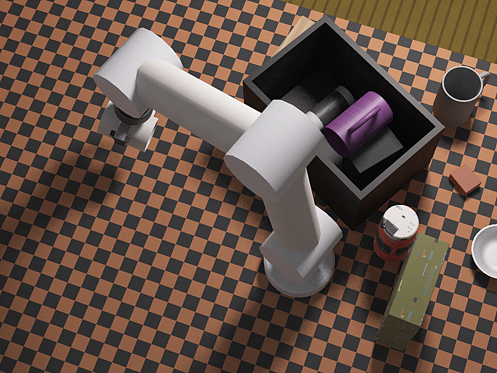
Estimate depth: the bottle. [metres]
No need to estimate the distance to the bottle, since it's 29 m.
Roughly 1.72 m. The 29 m figure must have the wrong number or unit.
